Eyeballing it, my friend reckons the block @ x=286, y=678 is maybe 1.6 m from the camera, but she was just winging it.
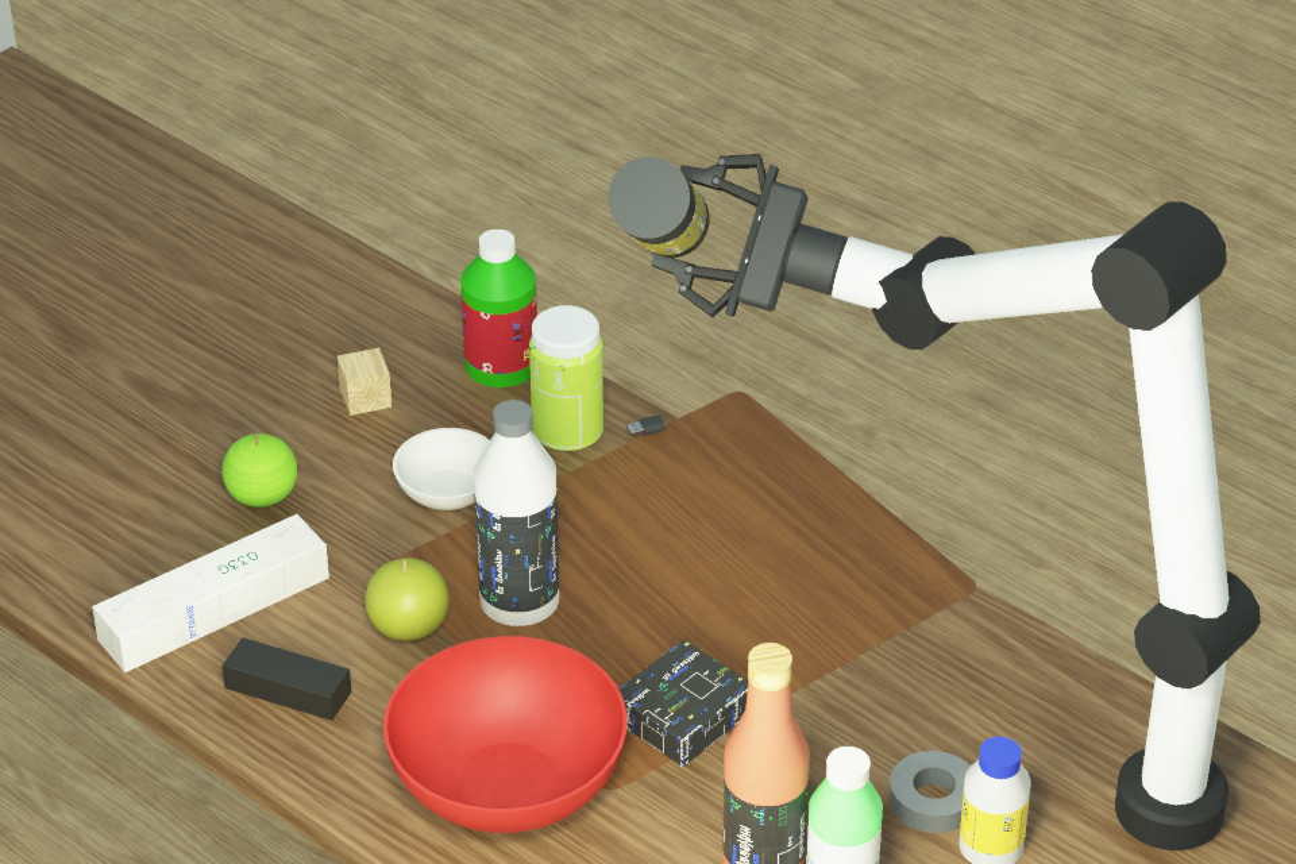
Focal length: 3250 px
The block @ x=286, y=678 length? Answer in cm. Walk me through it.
Distance ≈ 250.5 cm
Edge pixels: (226, 660), (348, 697)
Size in the image = √((348 − 226)² + (697 − 660)²) = 127 px
Real size = distance × size in the image / focal length = 250.5 × 127 / 3250 = 9.8 cm
